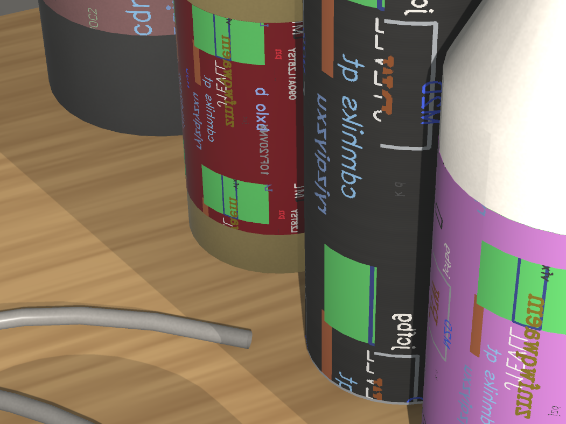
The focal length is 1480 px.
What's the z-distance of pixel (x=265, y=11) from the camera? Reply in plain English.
Looks like 39.3 centimeters.
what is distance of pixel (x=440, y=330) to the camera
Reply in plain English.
Around 33.2 centimeters.
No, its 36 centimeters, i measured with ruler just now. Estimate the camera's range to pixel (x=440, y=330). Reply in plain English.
It's 36 centimeters away.
